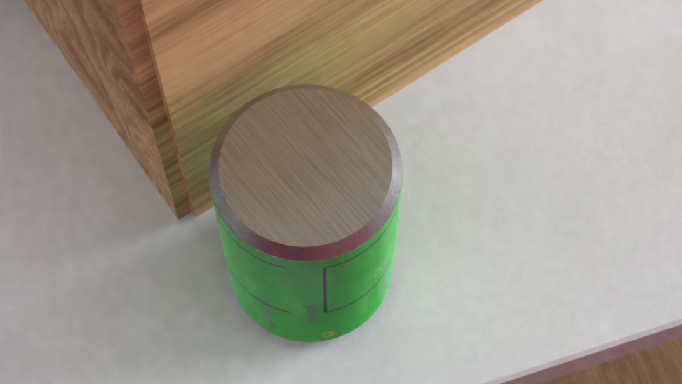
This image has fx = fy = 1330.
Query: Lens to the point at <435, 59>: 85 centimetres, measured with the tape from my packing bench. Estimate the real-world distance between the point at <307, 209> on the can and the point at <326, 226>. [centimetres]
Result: Straight line: 1.3 centimetres.
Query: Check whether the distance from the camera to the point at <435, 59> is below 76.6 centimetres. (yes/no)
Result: no
